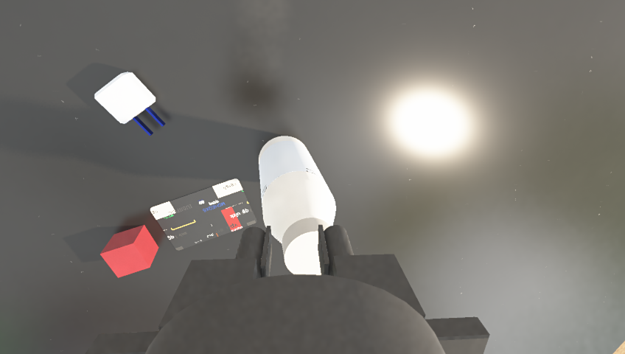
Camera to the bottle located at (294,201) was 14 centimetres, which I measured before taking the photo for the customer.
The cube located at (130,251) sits 20.9 centimetres from the camera.
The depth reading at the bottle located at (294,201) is 14 centimetres.
